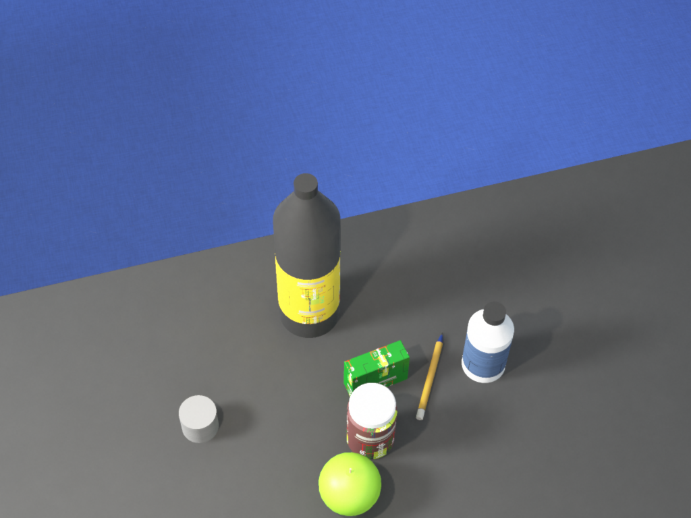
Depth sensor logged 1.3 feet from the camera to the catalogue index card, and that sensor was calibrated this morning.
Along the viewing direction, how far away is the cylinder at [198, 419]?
Around 5.3 feet.
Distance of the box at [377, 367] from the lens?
5.4 feet from the camera.
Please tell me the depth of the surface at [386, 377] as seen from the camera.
Close to 5.5 feet.
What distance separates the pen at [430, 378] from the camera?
It's 5.5 feet away.
